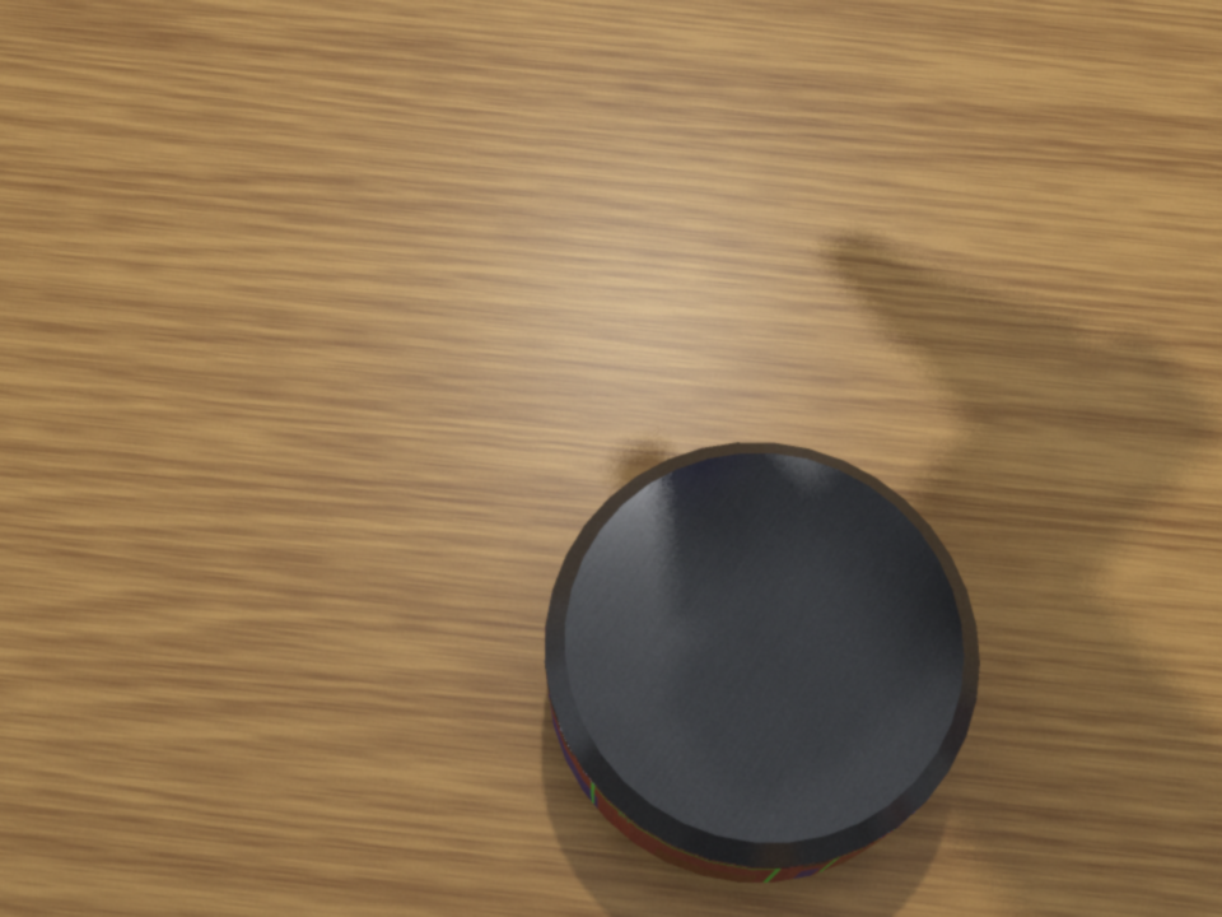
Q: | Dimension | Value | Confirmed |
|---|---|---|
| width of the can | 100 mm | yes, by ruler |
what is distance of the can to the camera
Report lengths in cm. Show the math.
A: Actual size: about 10.0 cm (as stated)
Endpoints: (545, 662), (979, 662)
Apparent size = 979 - 545 = 434 px
Focal length: about 1530 px
Depth = focal length * actual size / apparent size = 1530 * 10.0 / 434 = 35.3 cm
